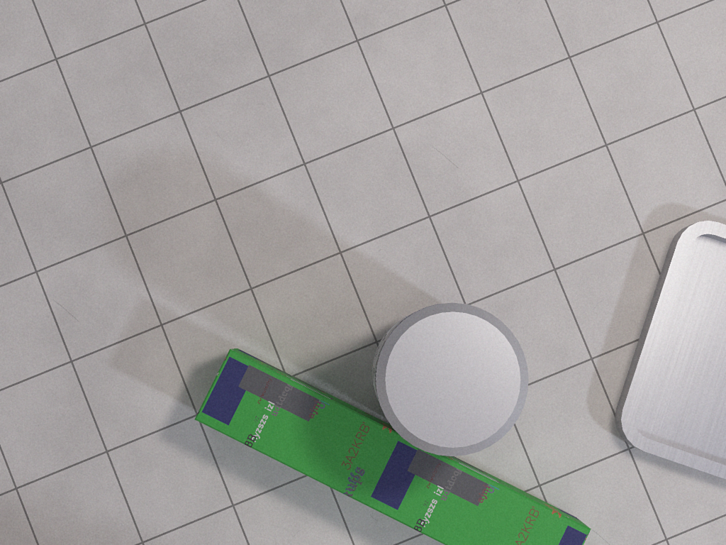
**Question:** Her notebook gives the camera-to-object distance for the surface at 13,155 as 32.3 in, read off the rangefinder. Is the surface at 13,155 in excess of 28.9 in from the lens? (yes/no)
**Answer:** Yes.

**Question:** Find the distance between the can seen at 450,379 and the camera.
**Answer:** About 26.2 in.

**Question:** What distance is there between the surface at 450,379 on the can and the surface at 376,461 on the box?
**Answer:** About 4.6 in.

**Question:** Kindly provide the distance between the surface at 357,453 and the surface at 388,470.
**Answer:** About 0.8 in.

